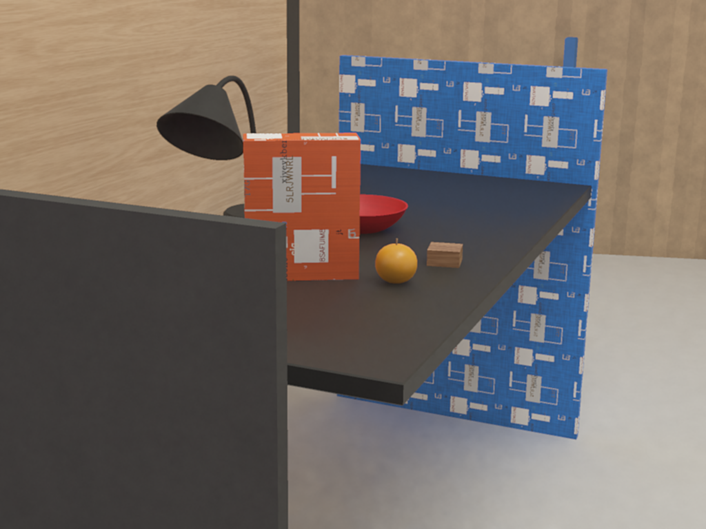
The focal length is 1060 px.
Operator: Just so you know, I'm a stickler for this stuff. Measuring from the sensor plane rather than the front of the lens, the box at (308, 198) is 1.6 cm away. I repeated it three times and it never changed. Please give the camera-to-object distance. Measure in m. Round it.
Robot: Roughly 1.6 m. The 1.6 cm figure must have the wrong number or unit.
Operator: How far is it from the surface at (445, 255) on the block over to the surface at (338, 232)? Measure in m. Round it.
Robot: Somewhere around 0.2 m.
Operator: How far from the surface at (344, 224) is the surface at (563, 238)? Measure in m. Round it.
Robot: ~0.9 m
